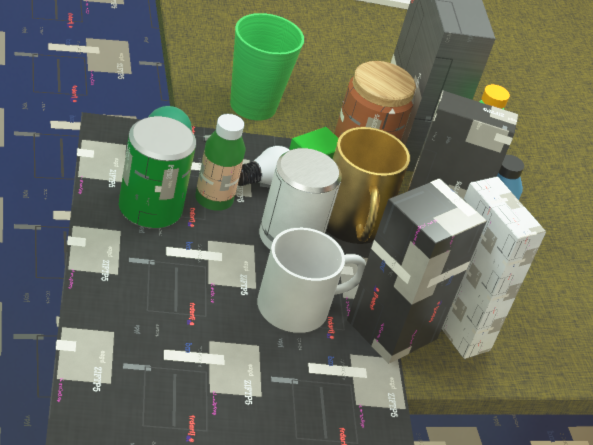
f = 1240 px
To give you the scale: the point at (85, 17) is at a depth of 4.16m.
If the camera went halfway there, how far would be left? 2.08m
